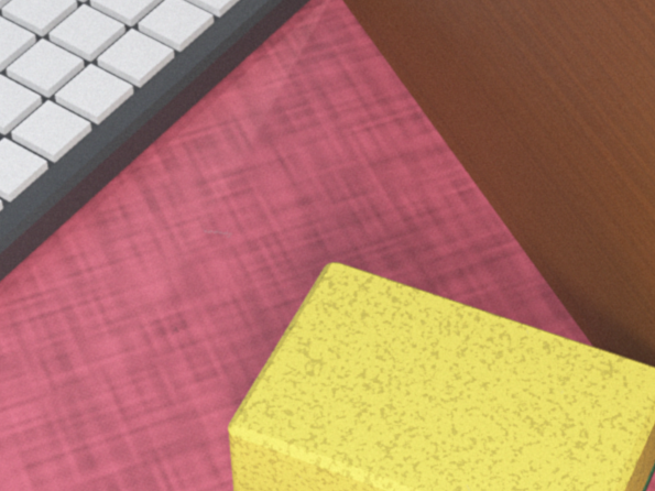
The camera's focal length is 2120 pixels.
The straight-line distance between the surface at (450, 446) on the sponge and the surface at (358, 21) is 19.8 centimeters.
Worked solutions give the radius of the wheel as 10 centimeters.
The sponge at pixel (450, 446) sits 51 centimeters from the camera.
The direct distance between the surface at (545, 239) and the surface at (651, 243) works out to 6.6 centimeters.
